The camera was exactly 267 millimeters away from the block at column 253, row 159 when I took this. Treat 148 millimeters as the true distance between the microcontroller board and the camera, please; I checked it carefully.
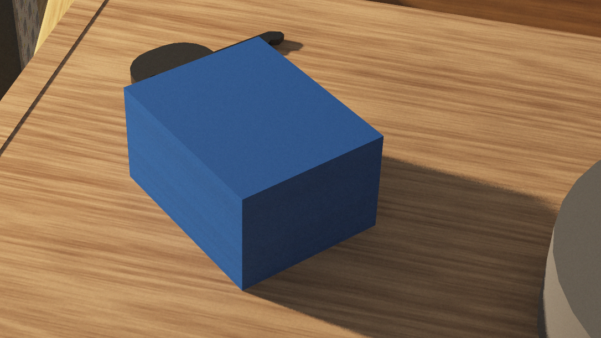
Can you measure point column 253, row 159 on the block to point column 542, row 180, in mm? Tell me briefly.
Straight line: 79 millimeters.
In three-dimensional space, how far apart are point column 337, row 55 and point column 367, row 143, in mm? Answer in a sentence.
I get 77 millimeters.
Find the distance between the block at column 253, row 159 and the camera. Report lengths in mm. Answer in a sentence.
You said it's 267 millimeters.
